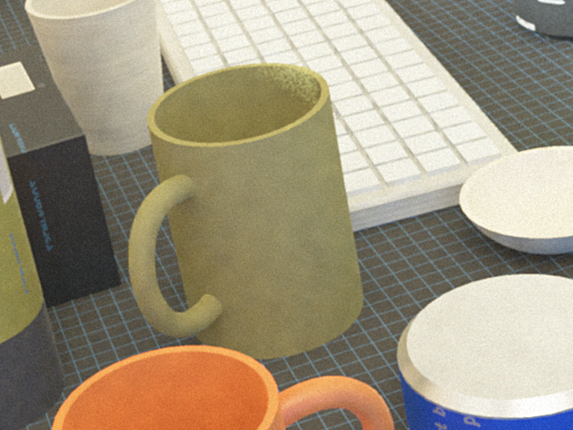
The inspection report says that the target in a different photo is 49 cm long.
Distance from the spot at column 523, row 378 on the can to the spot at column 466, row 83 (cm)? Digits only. 31.2
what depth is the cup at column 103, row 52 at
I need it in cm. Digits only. 78.7
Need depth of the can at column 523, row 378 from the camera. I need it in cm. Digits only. 54.4
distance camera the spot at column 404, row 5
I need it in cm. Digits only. 93.5
